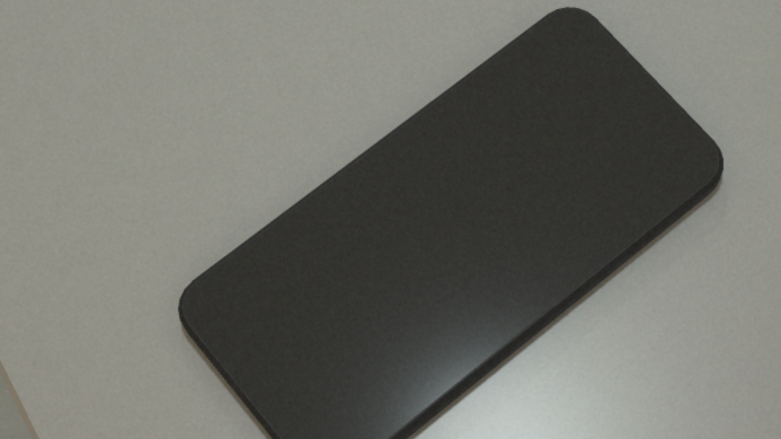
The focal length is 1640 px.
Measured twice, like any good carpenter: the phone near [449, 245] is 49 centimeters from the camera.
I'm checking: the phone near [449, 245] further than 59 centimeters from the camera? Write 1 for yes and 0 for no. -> 0
